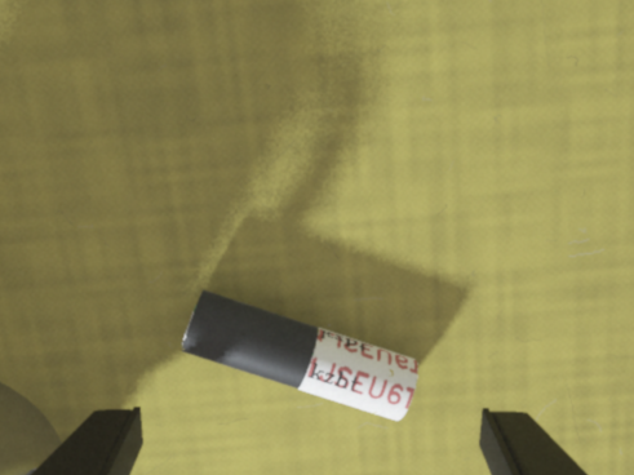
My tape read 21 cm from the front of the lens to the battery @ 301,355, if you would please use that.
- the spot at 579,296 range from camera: 23 cm.
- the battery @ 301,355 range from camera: 21 cm.
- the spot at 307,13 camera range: 20 cm.
